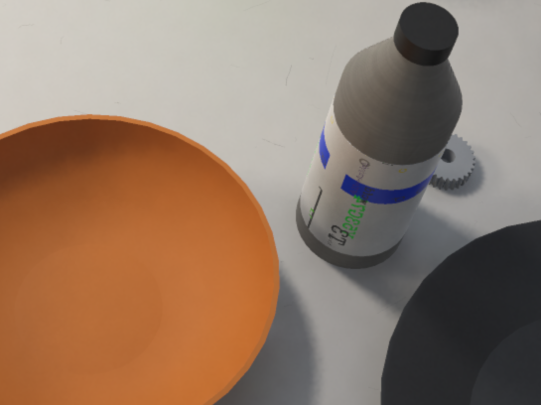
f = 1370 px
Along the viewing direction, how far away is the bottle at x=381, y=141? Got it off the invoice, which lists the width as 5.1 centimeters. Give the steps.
Real span = 5.1 cm (as stated)
Opposite edges: (330, 109), (439, 159)
Span in pixels = √((439 - 330)² + (159 - 109)²) = 120 px
Depth = focal length × real span / span in pixels = 1370 × 5.1 / 120 = 58.2 cm
